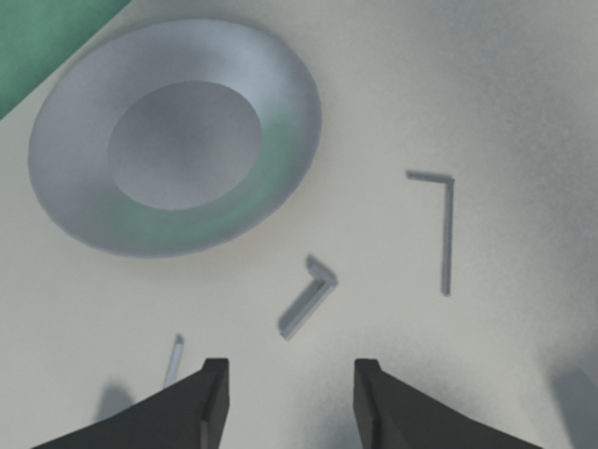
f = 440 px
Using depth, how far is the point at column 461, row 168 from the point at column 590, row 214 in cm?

7 cm.

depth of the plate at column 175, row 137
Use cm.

26.8 cm.

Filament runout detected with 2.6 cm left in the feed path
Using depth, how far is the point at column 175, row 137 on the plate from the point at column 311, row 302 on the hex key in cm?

13.2 cm.

